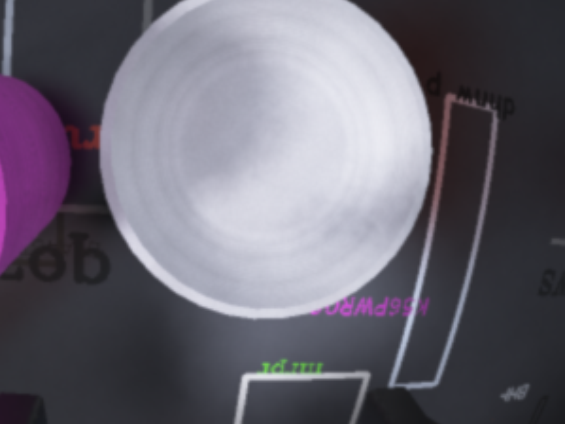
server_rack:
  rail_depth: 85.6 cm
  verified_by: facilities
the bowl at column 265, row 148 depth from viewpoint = 13.2 cm
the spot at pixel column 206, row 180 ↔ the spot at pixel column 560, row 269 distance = 16.4 cm
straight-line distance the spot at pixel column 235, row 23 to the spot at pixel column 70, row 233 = 7.9 cm
